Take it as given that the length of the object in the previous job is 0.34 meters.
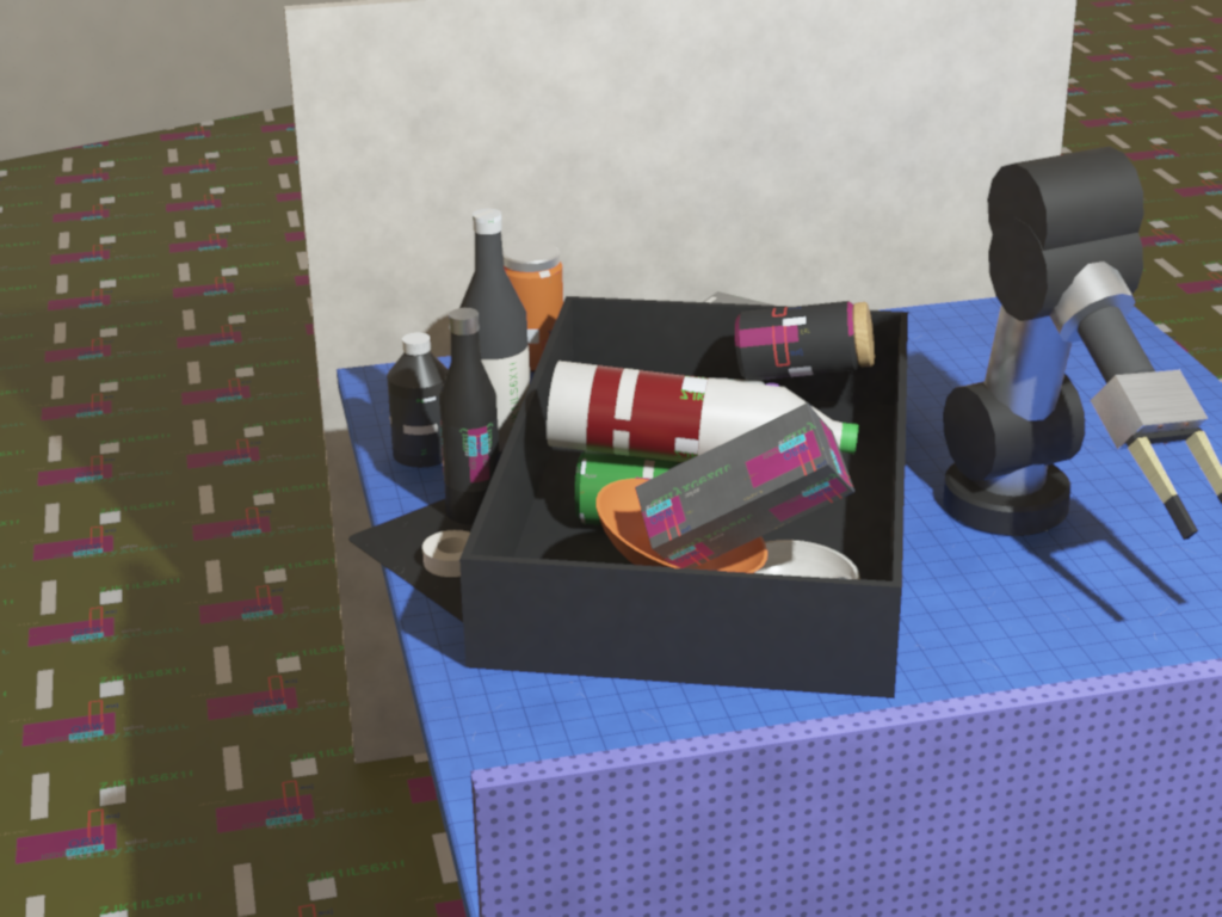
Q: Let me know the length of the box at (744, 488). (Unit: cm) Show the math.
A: Depth ≈ 182.4 cm
Endpoints: (648, 533), (837, 443)
Span in pixels = √((837 − 648)² + (533 − 443)²) = 209 px
Focal length ≈ 1950 px
True span = depth × span in pixels / focal length = 182.4 × 209 / 1950 = 19.5 cm
